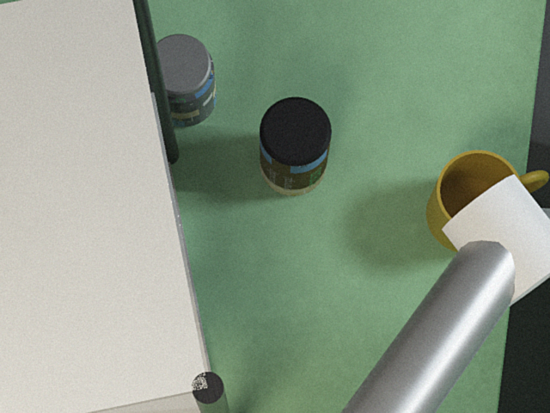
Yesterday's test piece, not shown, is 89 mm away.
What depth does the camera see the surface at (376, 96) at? 1494 mm
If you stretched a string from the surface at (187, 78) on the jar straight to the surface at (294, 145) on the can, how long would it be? 121 mm
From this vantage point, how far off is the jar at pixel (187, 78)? 1385 mm
